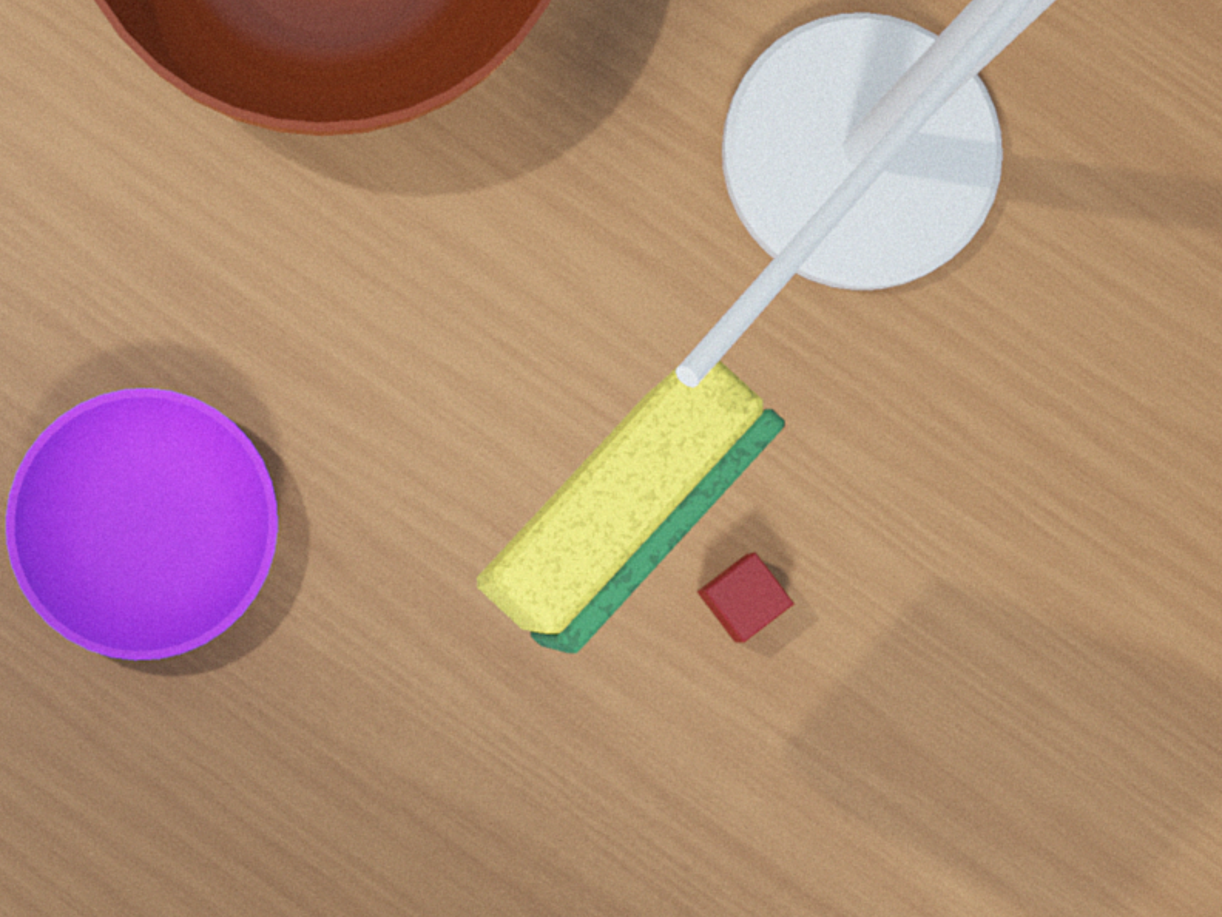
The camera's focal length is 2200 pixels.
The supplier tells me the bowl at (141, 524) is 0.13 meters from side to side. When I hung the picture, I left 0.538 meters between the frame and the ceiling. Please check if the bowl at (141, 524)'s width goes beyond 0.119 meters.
Yes.
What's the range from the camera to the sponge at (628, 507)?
0.679 meters.
